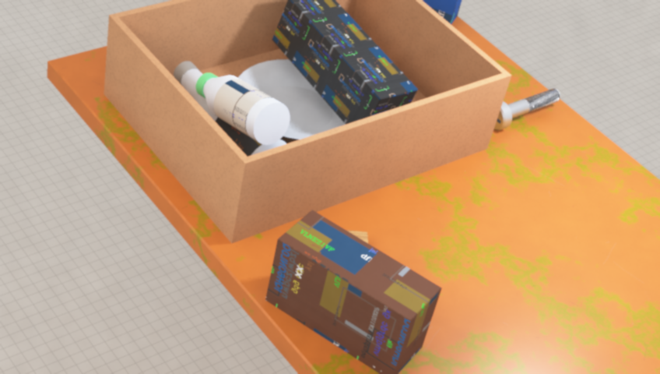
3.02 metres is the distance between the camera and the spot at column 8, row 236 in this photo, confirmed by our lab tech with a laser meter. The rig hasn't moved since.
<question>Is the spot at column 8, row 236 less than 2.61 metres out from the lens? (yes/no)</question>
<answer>no</answer>
